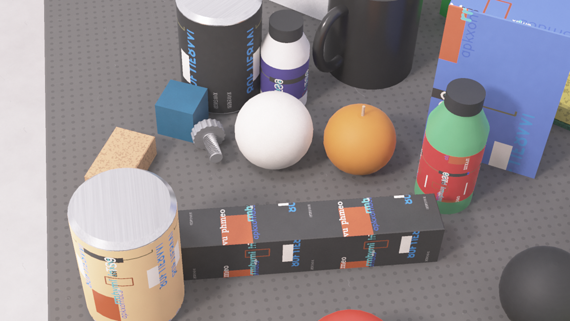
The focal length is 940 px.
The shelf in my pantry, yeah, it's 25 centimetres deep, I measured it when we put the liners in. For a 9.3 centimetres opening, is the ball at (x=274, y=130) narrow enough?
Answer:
Yes.
